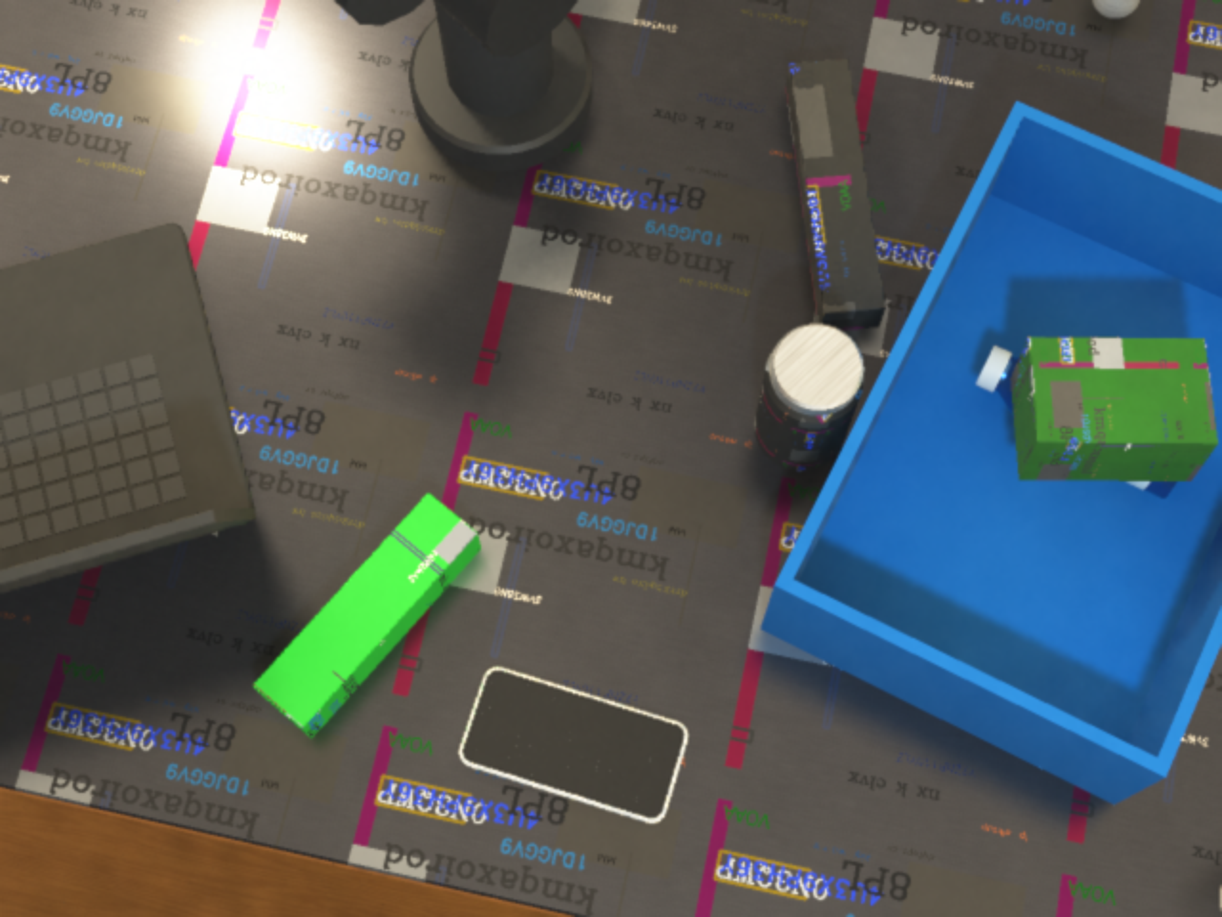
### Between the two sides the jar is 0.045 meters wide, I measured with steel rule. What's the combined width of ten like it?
0.45 meters

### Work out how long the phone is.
Roughly 0.106 meters

